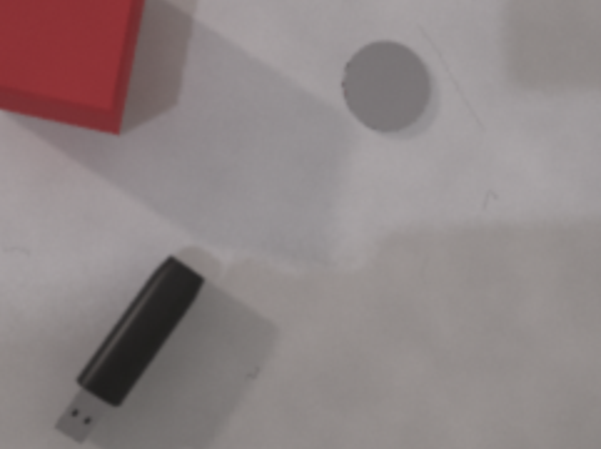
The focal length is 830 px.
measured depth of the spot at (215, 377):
22.5 cm.
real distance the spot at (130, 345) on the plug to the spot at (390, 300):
7.3 cm.
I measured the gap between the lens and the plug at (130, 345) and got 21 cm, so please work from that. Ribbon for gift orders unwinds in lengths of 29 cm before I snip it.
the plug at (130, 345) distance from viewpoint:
21 cm.
